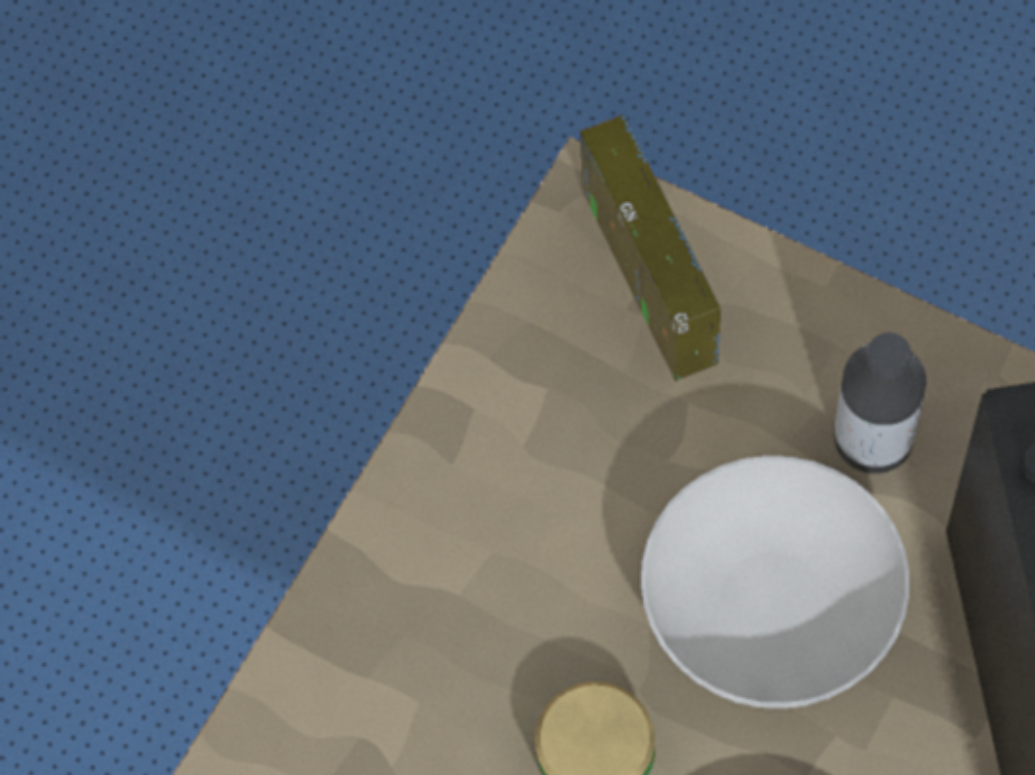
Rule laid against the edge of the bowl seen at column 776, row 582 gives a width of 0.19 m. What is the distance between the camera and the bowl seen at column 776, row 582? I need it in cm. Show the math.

True span = 19.0 cm (from the question)
Edges: (682, 489), (866, 673)
Span in pixels = sqrt((866 - 682)^2 + (673 - 489)^2) = 260 px
Focal length: about 2700 px
Distance from the camera = focal length * true span / span in pixels = 2700 * 19.0 / 260 = 197.3 cm
